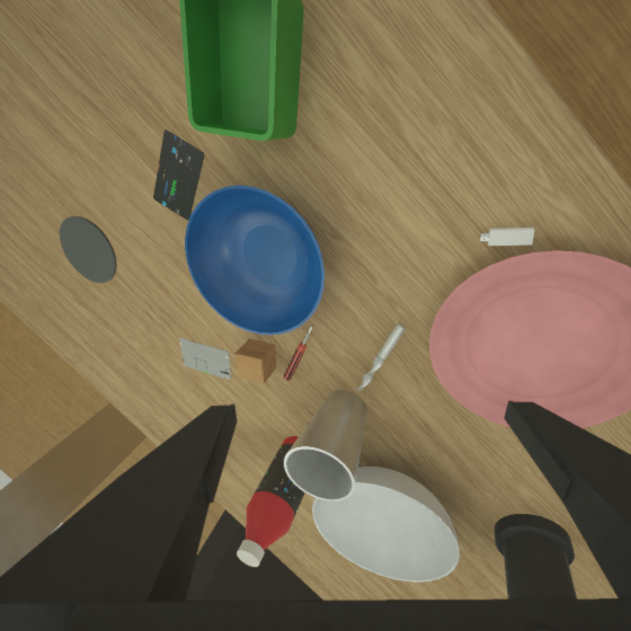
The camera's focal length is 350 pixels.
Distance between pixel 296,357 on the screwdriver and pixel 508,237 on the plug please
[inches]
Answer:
10.9 inches
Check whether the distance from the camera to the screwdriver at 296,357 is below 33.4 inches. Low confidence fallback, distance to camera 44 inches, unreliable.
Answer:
yes
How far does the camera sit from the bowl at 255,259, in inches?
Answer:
16.7 inches
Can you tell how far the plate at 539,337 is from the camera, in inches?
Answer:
13.8 inches
